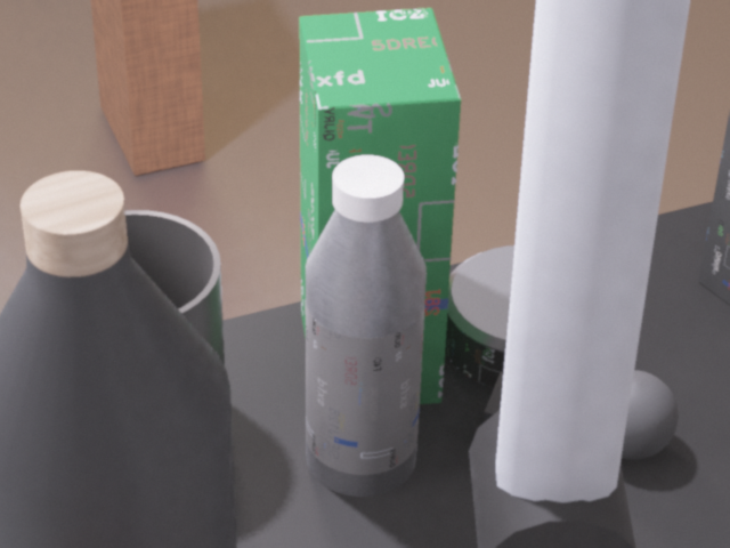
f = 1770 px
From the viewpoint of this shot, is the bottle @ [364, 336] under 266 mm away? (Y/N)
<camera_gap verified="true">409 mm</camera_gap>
N
